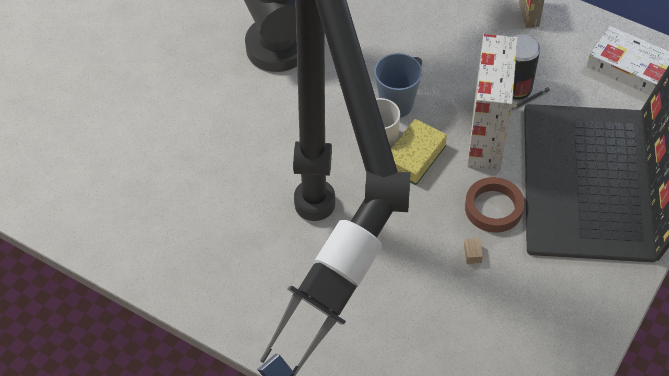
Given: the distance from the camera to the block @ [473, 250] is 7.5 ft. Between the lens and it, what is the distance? 7.5 ft.
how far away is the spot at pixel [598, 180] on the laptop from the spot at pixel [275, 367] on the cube 3.1 ft.
